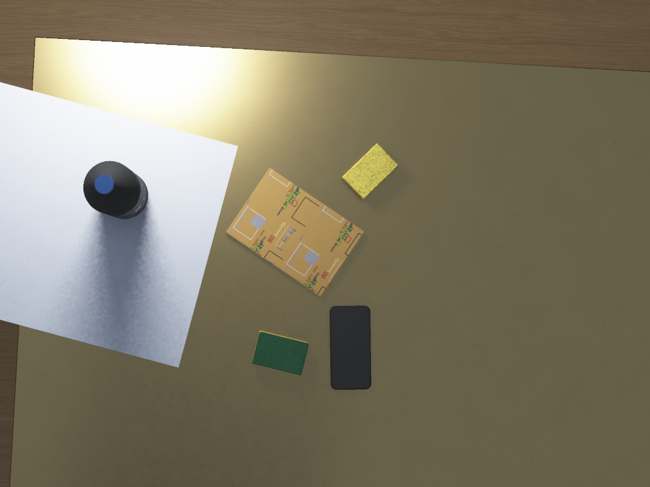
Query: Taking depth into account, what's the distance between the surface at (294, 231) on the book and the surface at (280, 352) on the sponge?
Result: I'd say 0.22 m.
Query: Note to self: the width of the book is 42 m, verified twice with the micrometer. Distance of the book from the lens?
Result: It's about 2.29 m away.
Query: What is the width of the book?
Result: 42 m can't be right. It looks like about 0.14 m.
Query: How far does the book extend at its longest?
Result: Maybe 0.21 m.
